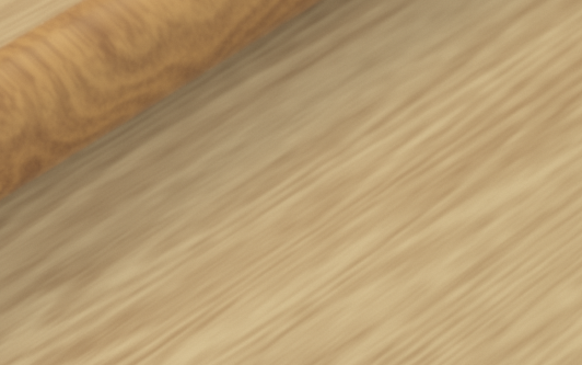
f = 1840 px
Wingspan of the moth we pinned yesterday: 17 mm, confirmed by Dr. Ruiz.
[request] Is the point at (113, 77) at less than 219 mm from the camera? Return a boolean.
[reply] false
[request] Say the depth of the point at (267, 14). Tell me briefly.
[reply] Approximately 374 mm.
